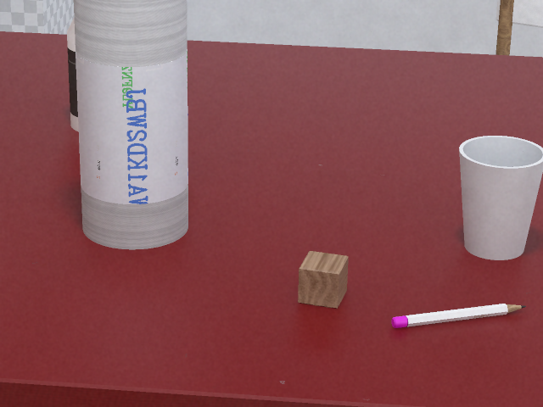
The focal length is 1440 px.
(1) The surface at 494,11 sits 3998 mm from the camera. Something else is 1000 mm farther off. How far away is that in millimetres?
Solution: 4998 mm
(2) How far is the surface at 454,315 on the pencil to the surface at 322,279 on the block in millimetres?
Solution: Roughly 100 mm
